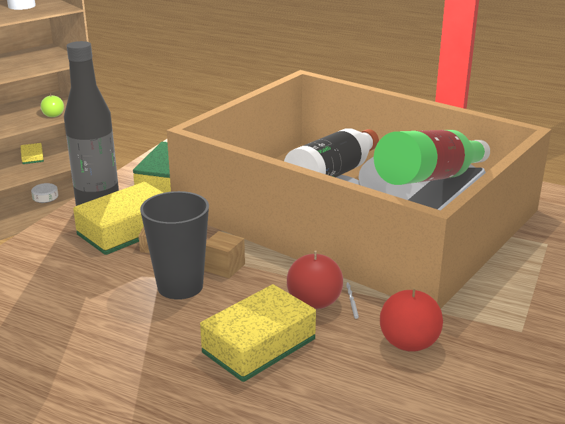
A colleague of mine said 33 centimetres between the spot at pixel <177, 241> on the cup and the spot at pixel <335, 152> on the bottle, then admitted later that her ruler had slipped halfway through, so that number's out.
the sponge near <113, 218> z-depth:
101.1 centimetres
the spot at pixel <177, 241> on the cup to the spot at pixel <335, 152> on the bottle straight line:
26.7 centimetres
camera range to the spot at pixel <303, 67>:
394.2 centimetres
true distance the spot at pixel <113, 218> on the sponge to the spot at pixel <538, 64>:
338.1 centimetres
